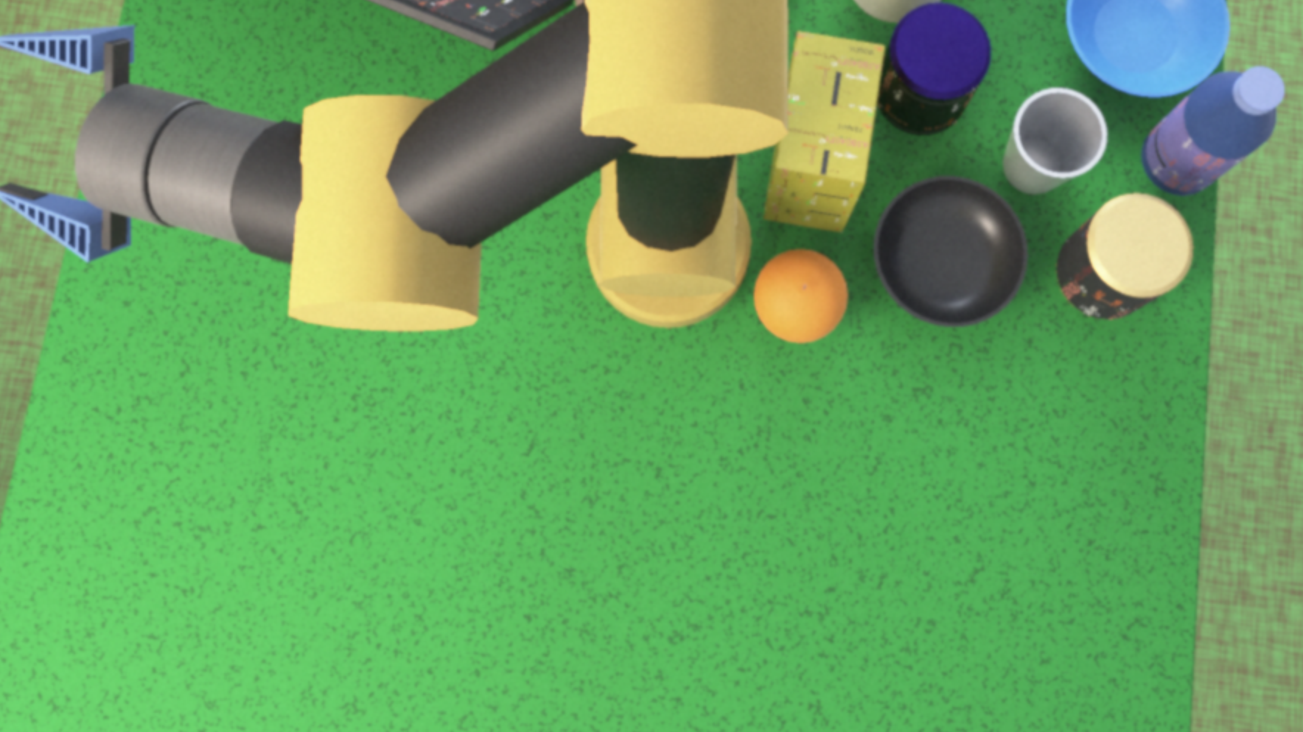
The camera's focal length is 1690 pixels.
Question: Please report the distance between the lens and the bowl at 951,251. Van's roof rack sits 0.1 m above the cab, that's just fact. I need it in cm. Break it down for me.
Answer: Actual span ≈ 11.4 cm
Edges: (874, 251), (1026, 251)
Apparent span = 1026 - 874 = 152 px
Depth = focal length * actual span / apparent span = 1690 * 11.4 / 152 = 126.8 cm
